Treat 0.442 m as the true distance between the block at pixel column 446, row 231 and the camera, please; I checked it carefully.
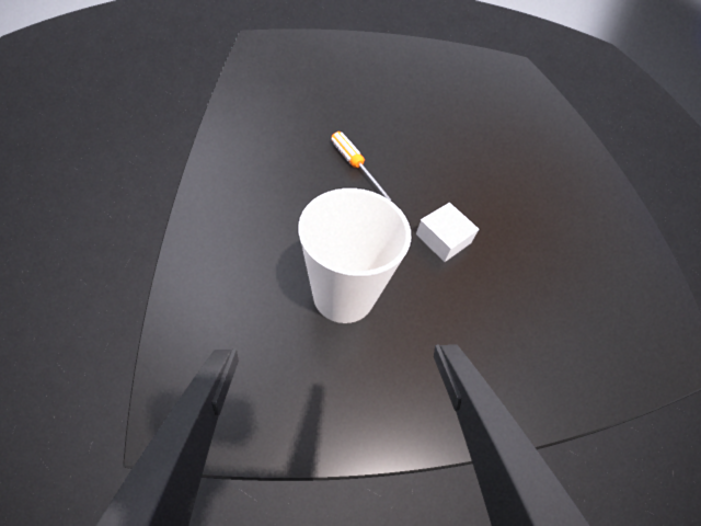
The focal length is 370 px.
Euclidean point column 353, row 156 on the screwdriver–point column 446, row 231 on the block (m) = 0.179
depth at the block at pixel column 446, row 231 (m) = 0.442
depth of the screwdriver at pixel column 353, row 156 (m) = 0.521
